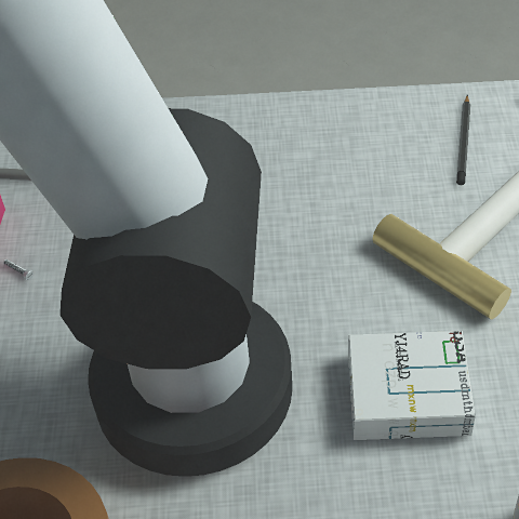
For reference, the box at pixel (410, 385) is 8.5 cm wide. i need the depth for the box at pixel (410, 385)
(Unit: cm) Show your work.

Physical size = 8.5 cm (as stated)
Opposite edges: (350, 387), (469, 382)
Size in the image = sqrt((469 - 350)^2 + (387 - 382)^2) = 119 px
Focal length: about 1050 px
Depth = focal length * physical size / size in the image = 1050 * 8.5 / 119 = 75.0 cm
